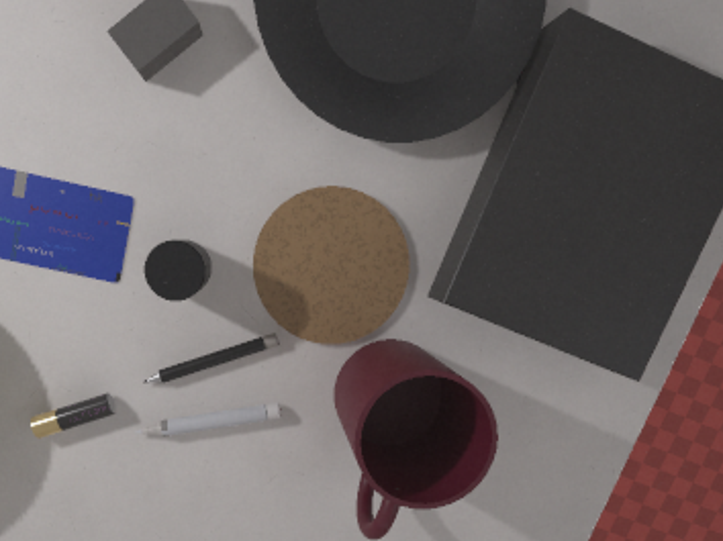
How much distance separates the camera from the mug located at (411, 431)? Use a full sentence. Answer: The mug located at (411, 431) has a depth from the camera of 16.8 in.
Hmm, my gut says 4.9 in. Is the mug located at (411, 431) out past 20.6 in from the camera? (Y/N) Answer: N
